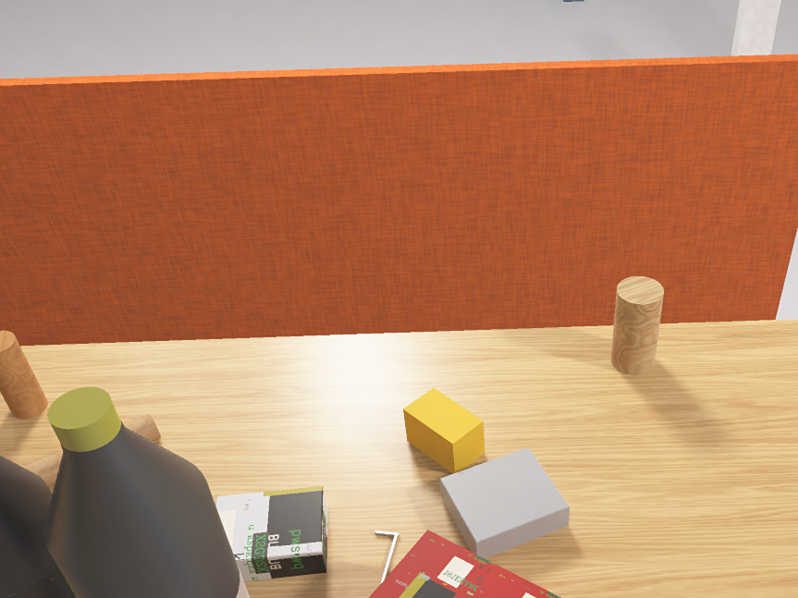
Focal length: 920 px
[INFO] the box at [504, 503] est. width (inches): 3.6
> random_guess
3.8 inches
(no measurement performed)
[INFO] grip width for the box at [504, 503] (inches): 3.6
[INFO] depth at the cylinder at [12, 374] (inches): 33.7
